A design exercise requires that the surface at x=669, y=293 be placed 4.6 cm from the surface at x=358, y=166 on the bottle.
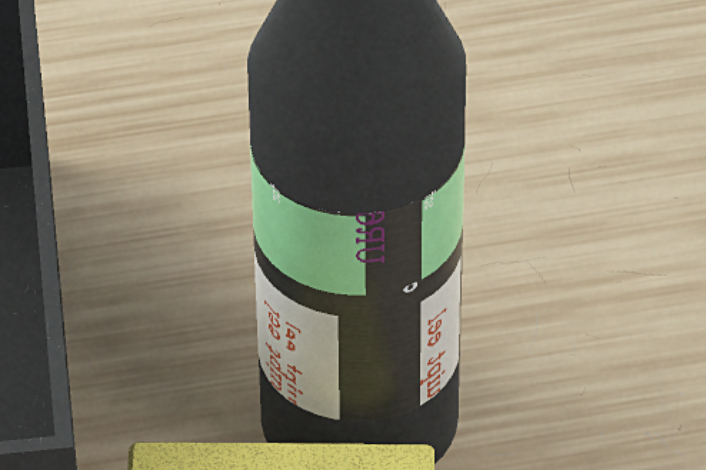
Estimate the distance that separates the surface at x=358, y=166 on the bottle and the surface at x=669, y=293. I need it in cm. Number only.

23.5

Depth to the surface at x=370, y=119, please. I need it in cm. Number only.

119.6

